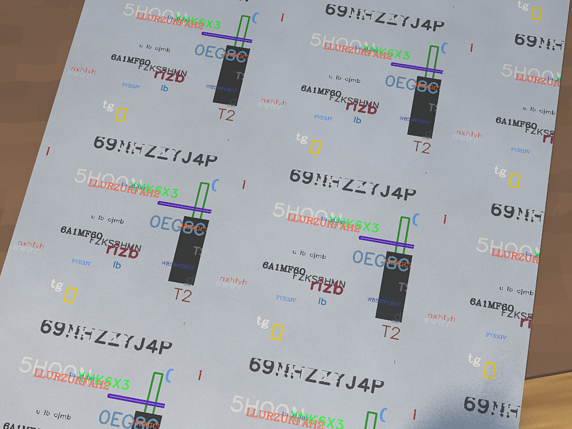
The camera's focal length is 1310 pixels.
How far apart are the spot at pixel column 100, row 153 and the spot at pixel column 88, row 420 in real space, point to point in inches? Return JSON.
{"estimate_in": 4.5}
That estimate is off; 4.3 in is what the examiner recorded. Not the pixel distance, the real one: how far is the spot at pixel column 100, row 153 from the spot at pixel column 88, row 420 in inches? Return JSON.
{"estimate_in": 4.3}
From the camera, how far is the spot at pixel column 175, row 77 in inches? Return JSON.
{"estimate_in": 21.1}
